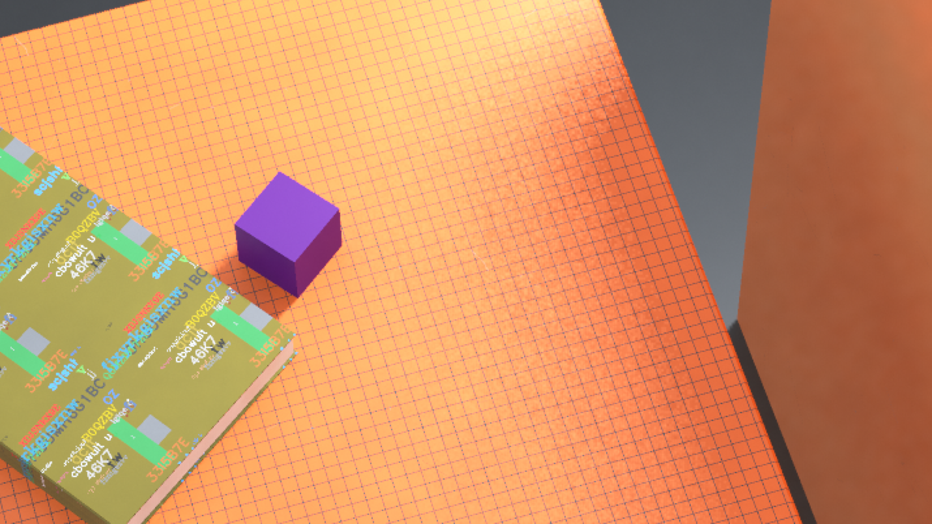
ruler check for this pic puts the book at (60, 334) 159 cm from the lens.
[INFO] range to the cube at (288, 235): 159 cm.
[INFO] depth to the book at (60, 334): 159 cm.
